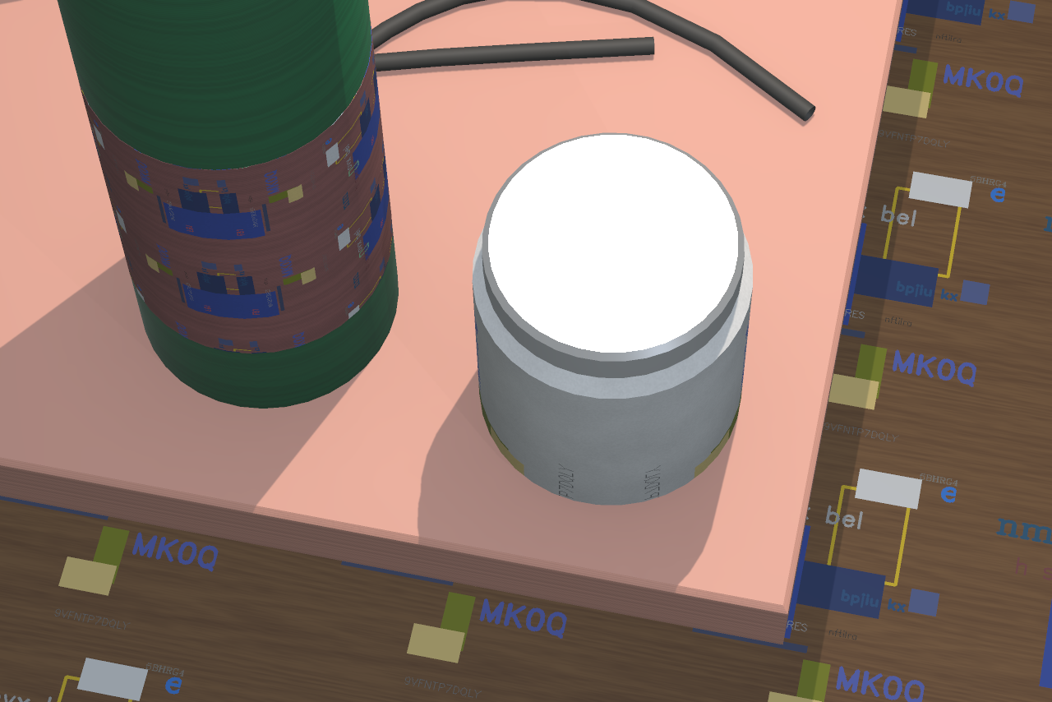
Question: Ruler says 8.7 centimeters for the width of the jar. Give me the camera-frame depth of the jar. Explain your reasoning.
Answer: Actual span ≈ 8.7 cm (your figure)
Edges: (474, 319), (749, 319)
Apparent span = 749 - 474 = 275 px
Focal length ≈ 3080 px
Distance = focal length * actual span / apparent span = 3080 * 8.7 / 275 = 97.4 cm
